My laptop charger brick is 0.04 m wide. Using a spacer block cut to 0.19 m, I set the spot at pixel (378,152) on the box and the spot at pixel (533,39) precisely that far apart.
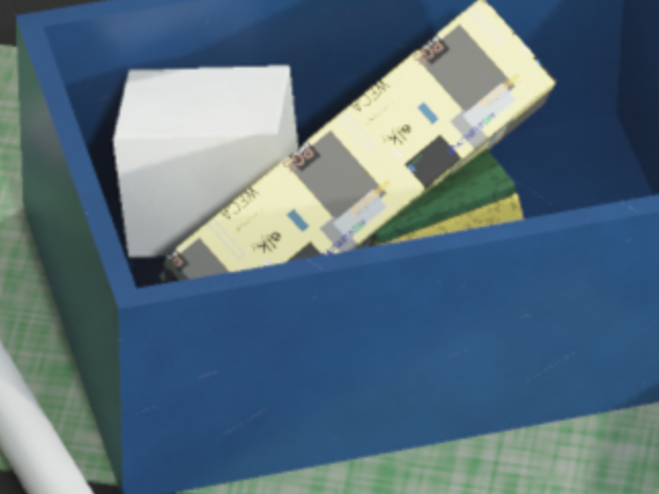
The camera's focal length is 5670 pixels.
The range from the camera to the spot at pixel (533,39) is 3.12 m.
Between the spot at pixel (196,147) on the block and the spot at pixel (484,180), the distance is 0.15 m.
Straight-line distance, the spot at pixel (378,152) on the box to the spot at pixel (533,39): 0.19 m.
